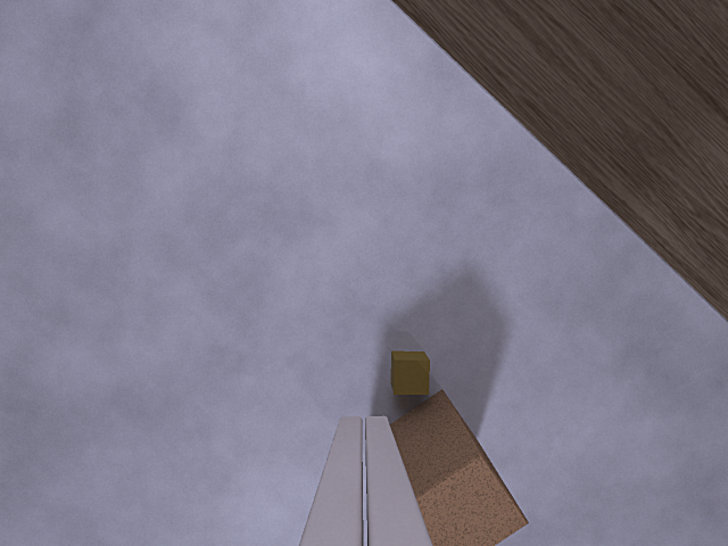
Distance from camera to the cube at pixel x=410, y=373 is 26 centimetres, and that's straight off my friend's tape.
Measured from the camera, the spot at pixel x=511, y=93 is 100.5 centimetres away.
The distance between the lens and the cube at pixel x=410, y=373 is 26 centimetres.
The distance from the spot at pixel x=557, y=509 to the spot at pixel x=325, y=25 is 31.5 centimetres.
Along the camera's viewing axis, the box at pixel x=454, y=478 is 19.9 centimetres out.
